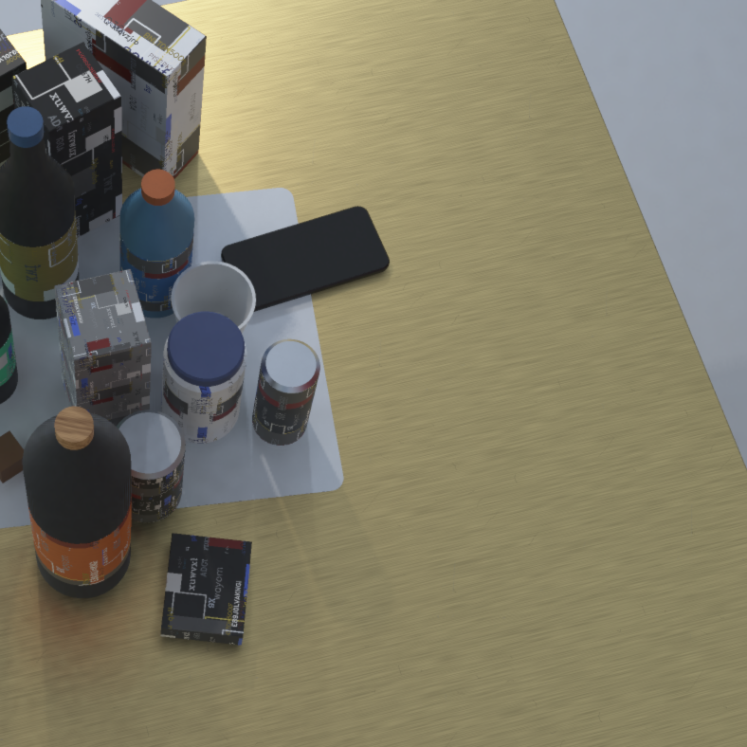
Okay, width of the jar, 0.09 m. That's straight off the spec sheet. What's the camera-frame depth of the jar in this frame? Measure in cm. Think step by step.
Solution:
Real size = 9.0 cm (from the question)
Edges: (163, 371), (243, 383)
Size in the image = √((243 - 163)² + (383 - 371)²) = 81 px
Focal length ≈ 1780 px
Depth = focal length × real size / size in the image = 1780 × 9.0 / 81 = 197.8 cm
